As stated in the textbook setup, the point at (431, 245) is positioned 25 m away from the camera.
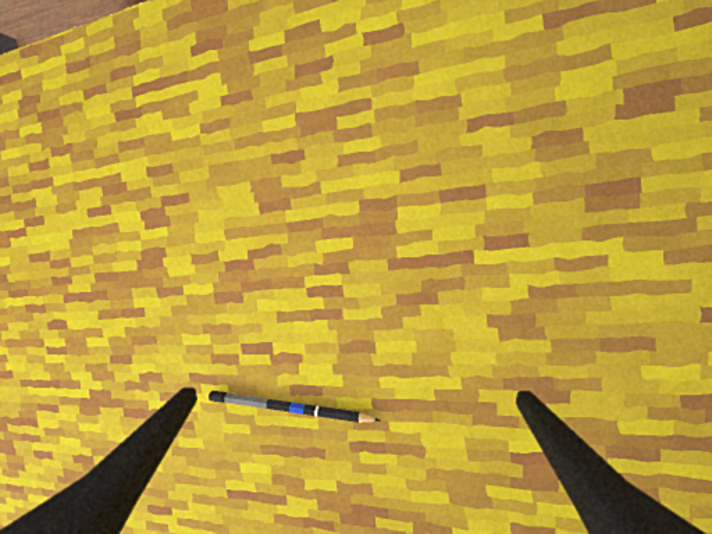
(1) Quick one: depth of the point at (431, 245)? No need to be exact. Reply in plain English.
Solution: It looks closer to 25cm, so I'd double-check that 25 m.
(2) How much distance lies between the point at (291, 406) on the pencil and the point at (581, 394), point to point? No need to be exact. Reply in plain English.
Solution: About 21cm.
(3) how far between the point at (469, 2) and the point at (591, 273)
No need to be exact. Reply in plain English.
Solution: My estimate is 19cm.
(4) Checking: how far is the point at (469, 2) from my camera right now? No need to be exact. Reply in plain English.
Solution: Maybe 23cm.
